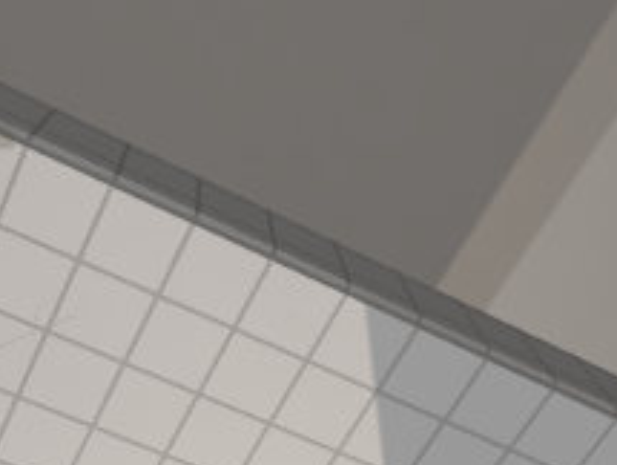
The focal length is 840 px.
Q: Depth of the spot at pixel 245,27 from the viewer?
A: ~94.5 cm
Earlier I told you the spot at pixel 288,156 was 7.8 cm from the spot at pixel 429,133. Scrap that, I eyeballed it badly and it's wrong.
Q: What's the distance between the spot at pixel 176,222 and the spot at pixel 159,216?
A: ~0.3 cm
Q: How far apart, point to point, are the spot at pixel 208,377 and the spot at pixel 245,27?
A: ~81.4 cm
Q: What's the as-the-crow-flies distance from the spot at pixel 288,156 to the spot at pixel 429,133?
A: ~16.5 cm
